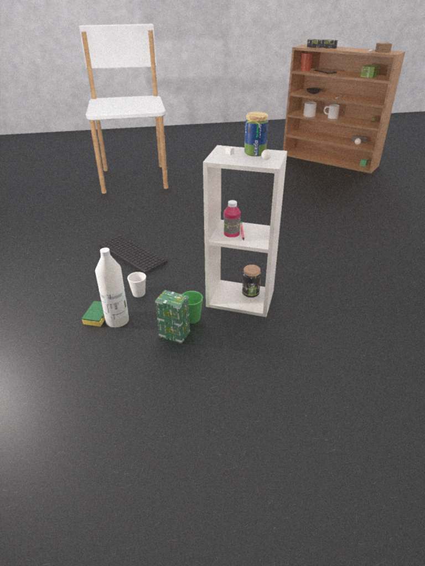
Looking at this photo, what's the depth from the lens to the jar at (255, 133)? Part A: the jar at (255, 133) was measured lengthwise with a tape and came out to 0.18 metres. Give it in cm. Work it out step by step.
Physical size ≈ 18.0 cm (given)
Opposite edges: (255, 156), (257, 112)
Size in the image = √((257 − 255)² + (156 − 112)²) = 44 px
Focal length ≈ 420 px
Depth = focal length × physical size / size in the image = 420 × 18.0 / 44 = 171.8 cm
